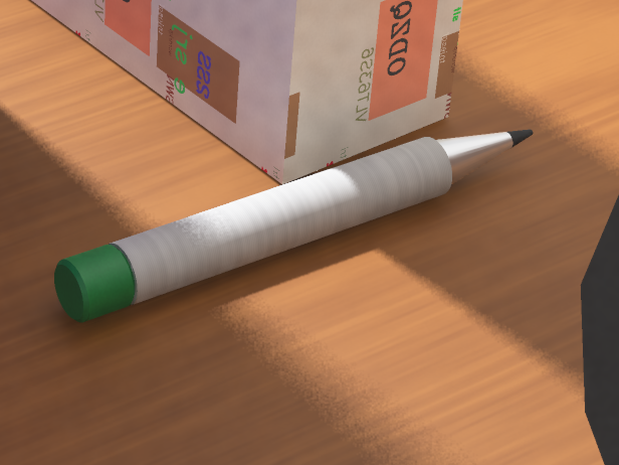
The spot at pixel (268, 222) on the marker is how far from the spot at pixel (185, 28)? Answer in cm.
about 7.3 centimetres
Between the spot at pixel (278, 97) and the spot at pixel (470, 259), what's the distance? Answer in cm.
about 6.4 centimetres
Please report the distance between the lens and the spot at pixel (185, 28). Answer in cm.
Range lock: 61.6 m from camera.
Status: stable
About 61.6 centimetres, going by the photo. Is 61.6 m a typo?
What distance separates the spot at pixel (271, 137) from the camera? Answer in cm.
about 60.1 centimetres
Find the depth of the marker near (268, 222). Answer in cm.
about 56.8 centimetres
